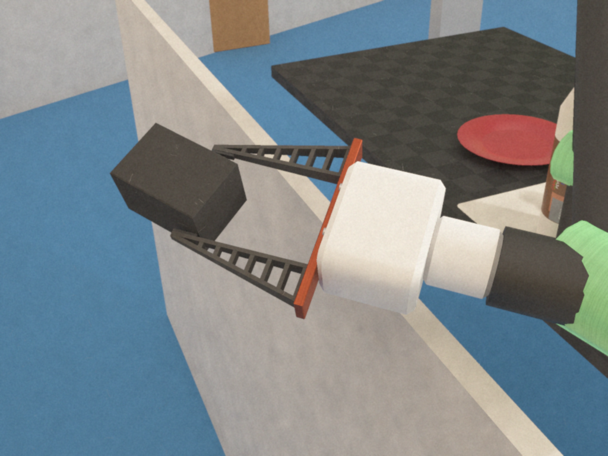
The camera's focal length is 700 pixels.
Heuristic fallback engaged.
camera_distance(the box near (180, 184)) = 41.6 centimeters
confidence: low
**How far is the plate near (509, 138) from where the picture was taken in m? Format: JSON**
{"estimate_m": 1.21}

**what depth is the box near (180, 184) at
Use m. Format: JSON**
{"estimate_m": 0.448}

